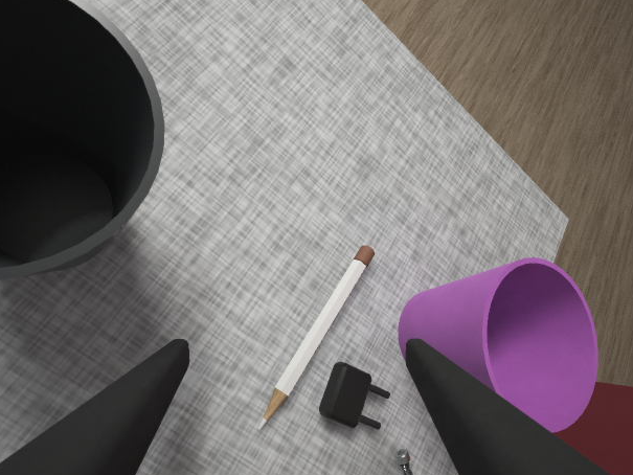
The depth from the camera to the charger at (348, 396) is 234mm.
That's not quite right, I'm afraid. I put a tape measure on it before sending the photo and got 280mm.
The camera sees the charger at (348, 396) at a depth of 280mm.
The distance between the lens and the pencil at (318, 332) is 285mm.
